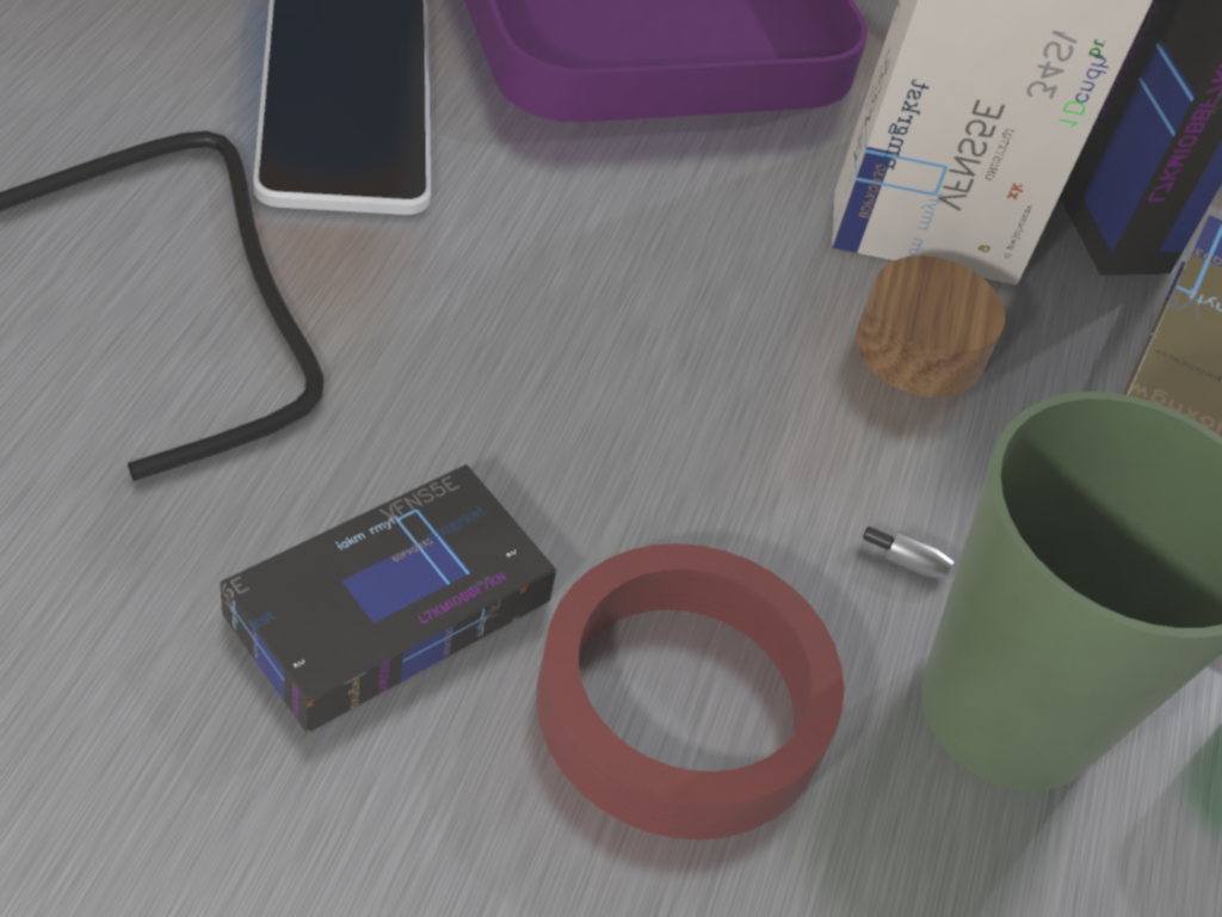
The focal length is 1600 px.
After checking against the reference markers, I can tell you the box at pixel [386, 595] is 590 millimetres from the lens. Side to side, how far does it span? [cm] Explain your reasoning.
Distance from the camera = 59.0 cm, as given
Edges: (350, 519), (429, 665)
Size in pixels = sqrt((429 - 350)^2 + (665 - 519)^2) = 166 px
Physical size = distance from the camera * size in pixels / focal length = 59.0 * 166 / 1600 = 6.1 cm
